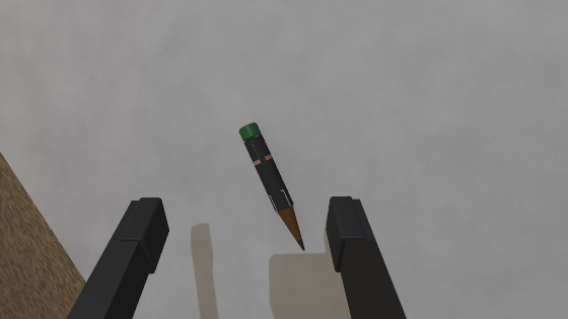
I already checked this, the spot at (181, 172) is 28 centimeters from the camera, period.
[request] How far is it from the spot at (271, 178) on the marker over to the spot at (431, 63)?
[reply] 14 centimeters.
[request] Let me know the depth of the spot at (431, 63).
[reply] 21 centimeters.
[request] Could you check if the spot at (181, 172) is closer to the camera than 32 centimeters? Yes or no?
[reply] Yes.
